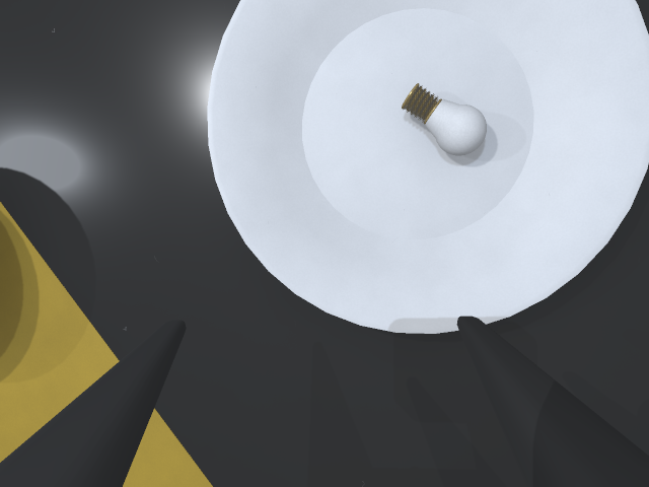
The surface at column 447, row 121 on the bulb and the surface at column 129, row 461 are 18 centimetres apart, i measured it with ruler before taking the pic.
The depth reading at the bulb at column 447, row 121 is 19.9 centimetres.
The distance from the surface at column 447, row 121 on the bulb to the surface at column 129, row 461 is 18 centimetres.
